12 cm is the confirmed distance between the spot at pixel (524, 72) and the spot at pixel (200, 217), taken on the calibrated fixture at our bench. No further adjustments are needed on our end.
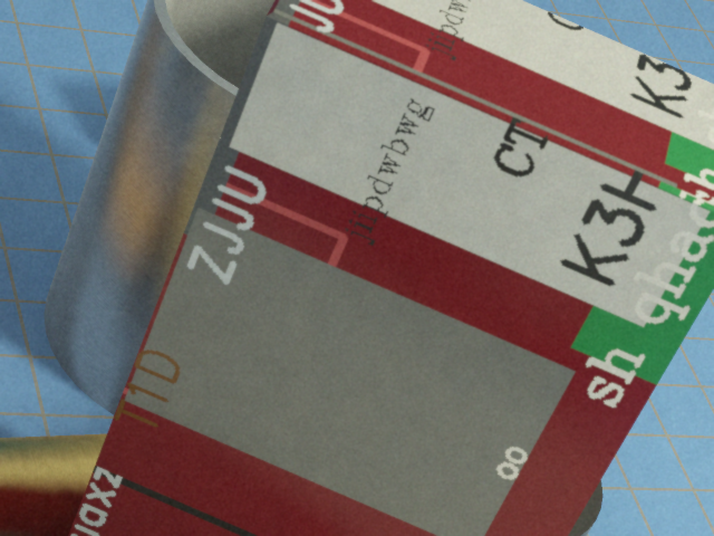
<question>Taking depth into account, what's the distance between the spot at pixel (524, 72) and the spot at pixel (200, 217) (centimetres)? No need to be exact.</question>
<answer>I'll go with the given 12 cm.</answer>
